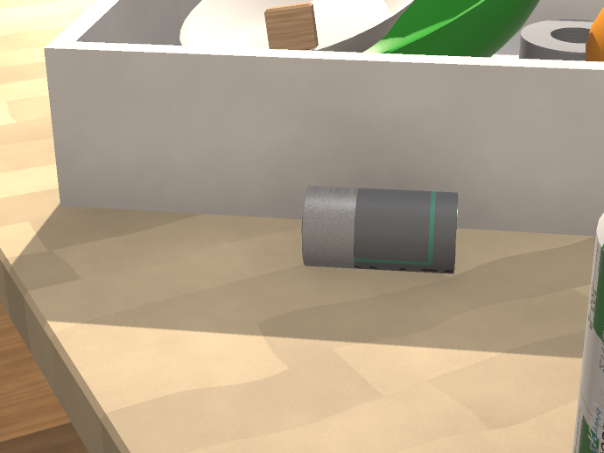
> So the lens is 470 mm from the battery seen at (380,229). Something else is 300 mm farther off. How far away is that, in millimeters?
770 mm
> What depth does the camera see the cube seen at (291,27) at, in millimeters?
578 mm
